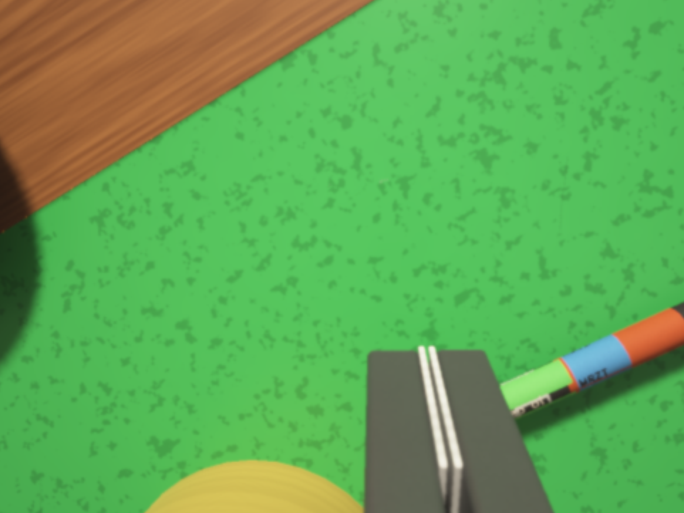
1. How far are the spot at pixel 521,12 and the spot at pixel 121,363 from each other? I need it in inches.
5.3 inches
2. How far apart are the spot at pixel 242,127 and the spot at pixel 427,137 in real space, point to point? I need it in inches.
1.8 inches
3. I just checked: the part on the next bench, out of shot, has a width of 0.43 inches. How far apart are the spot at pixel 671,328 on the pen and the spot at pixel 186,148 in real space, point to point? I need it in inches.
4.9 inches
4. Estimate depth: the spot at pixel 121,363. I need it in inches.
5.2 inches
